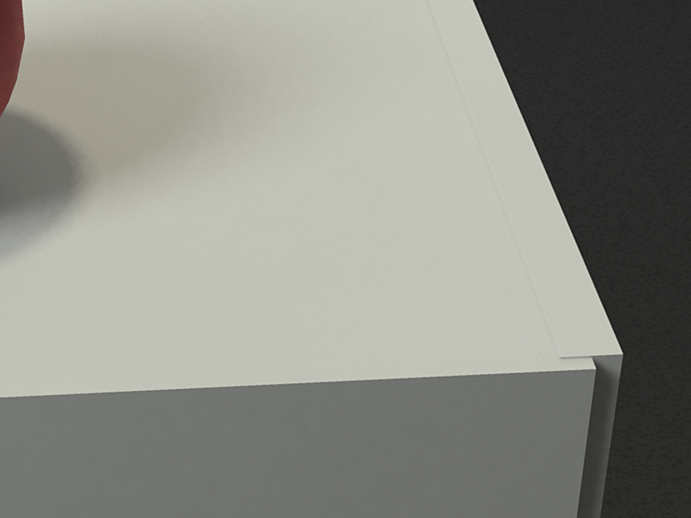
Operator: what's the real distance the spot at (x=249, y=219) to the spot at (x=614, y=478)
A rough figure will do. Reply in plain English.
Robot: The distance from the spot at (x=249, y=219) to the spot at (x=614, y=478) is 83 centimetres.
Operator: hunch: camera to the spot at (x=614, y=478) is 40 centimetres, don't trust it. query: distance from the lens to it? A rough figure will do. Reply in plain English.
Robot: The depth of the spot at (x=614, y=478) is 115 centimetres.
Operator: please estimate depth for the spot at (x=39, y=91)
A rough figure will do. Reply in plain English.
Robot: The z-distance from the camera to the spot at (x=39, y=91) is 40 centimetres.
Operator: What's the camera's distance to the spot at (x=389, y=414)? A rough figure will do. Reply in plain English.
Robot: Relative to the camera, the spot at (x=389, y=414) sits at a depth of 31 centimetres.
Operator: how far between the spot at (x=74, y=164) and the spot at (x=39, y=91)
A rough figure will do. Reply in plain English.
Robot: Between the spot at (x=74, y=164) and the spot at (x=39, y=91), the distance is 4 centimetres.
